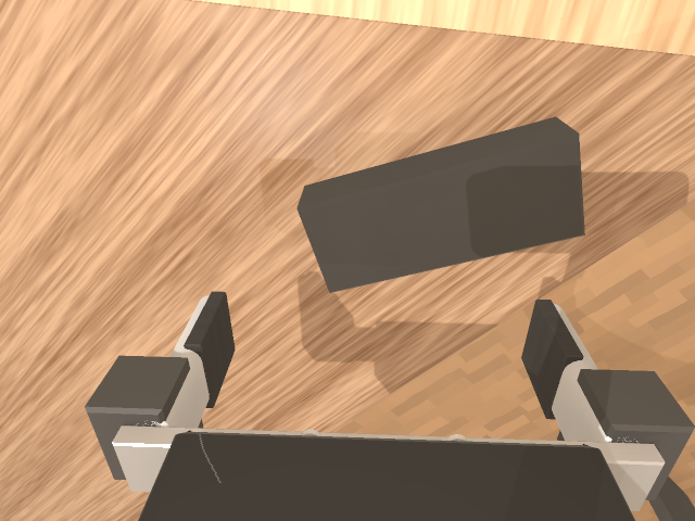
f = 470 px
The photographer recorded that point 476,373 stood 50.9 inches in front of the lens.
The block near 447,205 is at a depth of 6.8 inches.
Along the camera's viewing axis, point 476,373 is 50.9 inches out.
